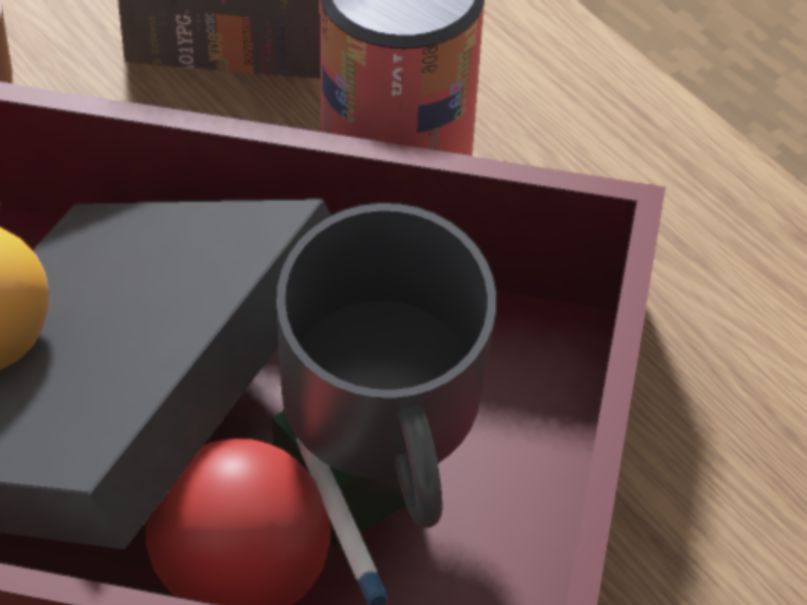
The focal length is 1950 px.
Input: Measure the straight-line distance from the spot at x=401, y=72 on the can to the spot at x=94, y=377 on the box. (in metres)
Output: A string stretched from the spot at x=401, y=72 on the can to the spot at x=94, y=377 on the box would measure 0.206 m.
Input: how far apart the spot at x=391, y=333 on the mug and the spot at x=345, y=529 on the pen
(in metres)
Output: The spot at x=391, y=333 on the mug and the spot at x=345, y=529 on the pen are 0.093 m apart.
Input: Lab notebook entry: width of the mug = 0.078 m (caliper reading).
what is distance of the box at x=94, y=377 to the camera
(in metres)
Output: The depth at the box at x=94, y=377 is 0.755 m.
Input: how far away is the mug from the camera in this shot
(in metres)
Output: In camera coordinates, the mug has a depth of 0.779 m.
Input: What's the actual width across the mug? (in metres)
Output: In reality, the mug is 0.078 m wide.
